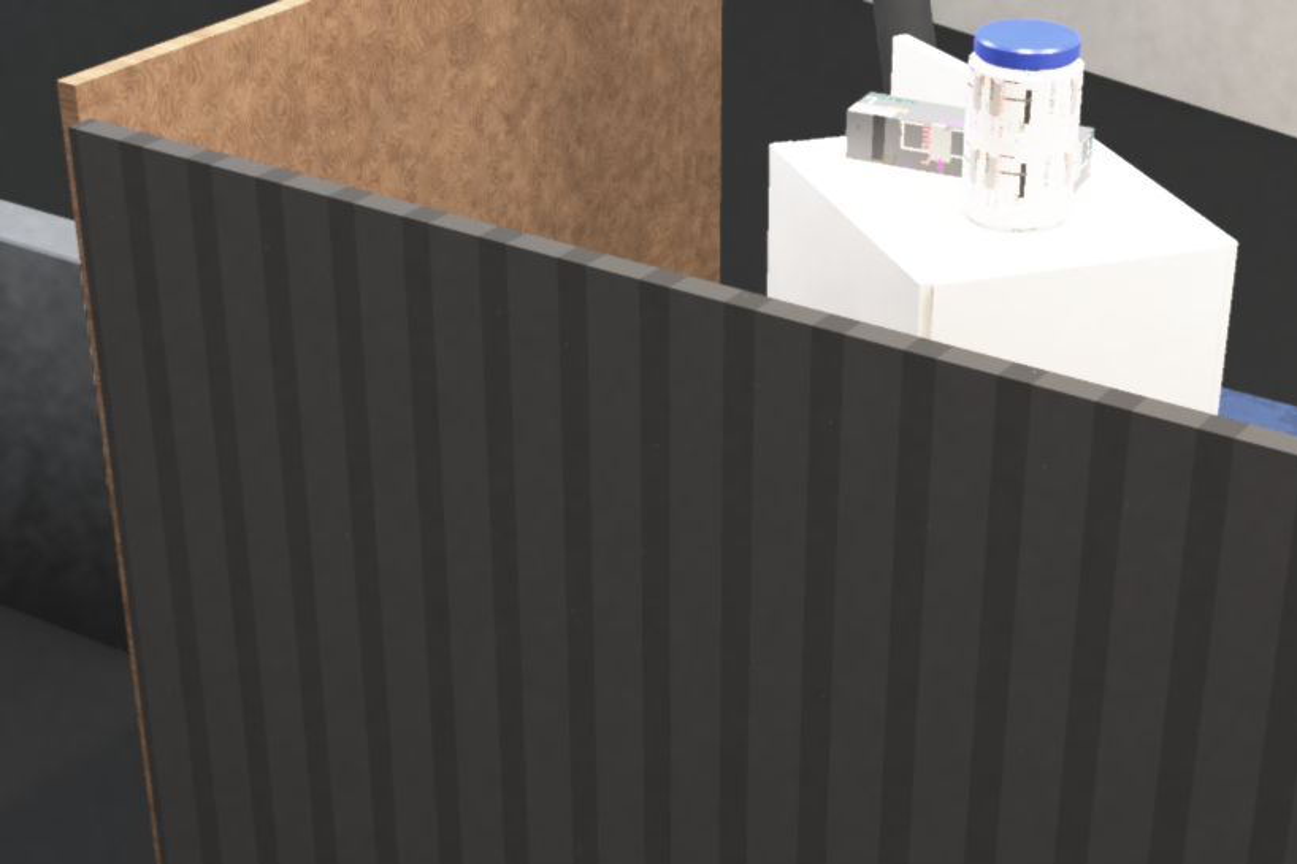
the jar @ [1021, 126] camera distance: 177cm.
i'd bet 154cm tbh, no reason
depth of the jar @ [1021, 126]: 177cm.
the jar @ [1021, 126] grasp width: 8cm.
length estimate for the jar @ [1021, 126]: 15cm.
